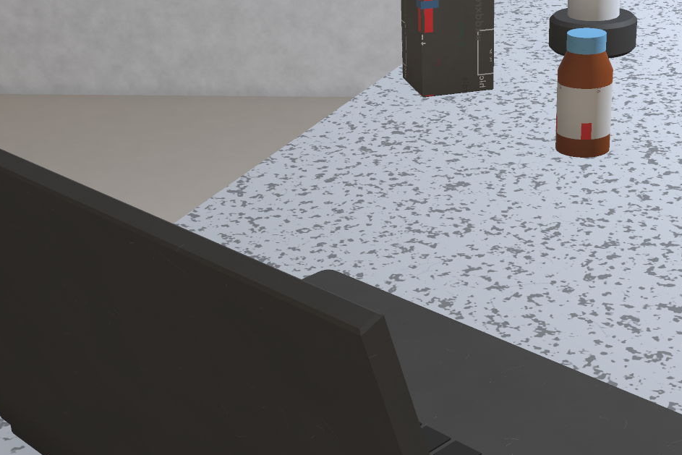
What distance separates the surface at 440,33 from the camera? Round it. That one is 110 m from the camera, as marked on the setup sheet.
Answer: That 110 m doesn't fit this picture. I'd estimate 110 cm.
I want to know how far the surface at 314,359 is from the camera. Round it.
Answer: about 31 cm
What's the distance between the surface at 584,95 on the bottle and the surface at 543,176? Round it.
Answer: about 7 cm
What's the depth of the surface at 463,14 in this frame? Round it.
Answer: about 110 cm
